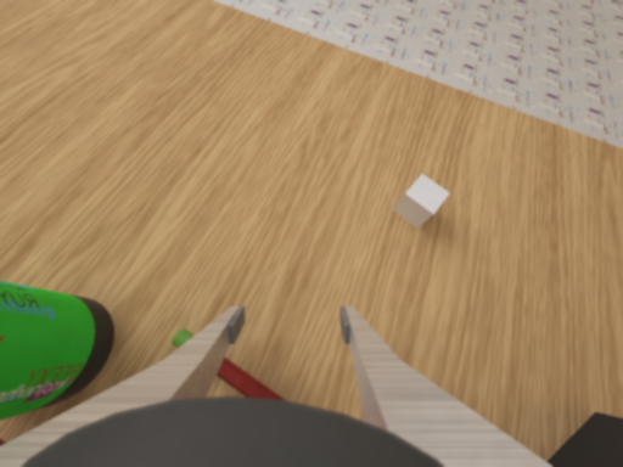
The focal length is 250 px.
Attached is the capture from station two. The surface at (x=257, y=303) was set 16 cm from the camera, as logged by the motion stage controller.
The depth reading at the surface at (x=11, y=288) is 10 cm.
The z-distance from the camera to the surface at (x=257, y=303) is 16 cm.
